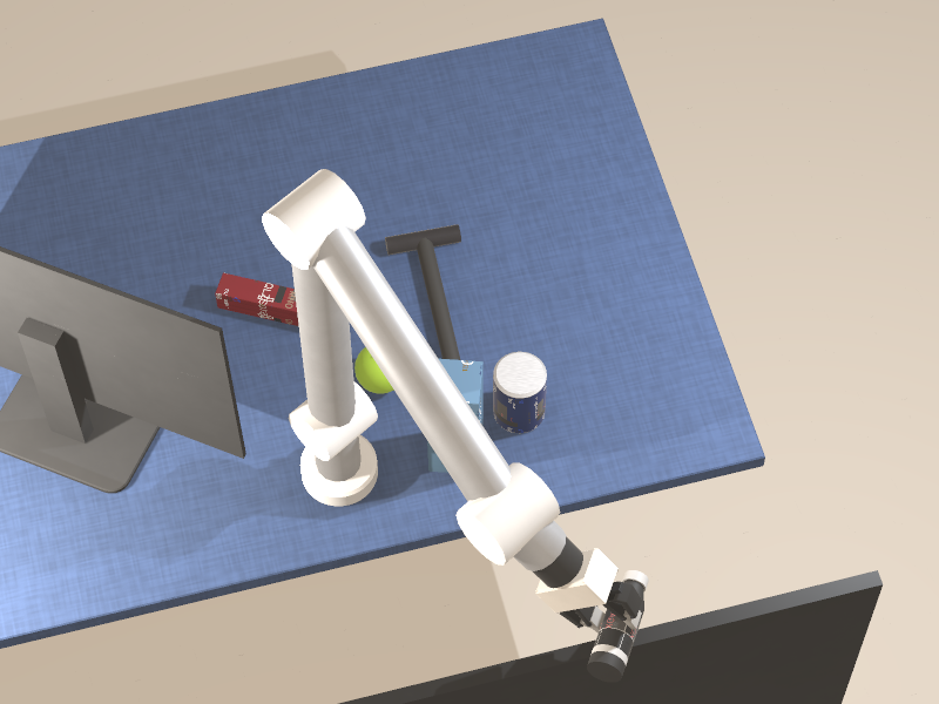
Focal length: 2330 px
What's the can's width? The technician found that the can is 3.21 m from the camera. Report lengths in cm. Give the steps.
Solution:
Distance from the camera ≈ 321.0 cm, as given
Endpoints: (493, 392), (545, 392)
Size in pixels = 545 − 493 = 52 px
Real size = distance from the camera × size in pixels ÷ focal length = 321.0 × 52 ÷ 2330 = 7.2 cm
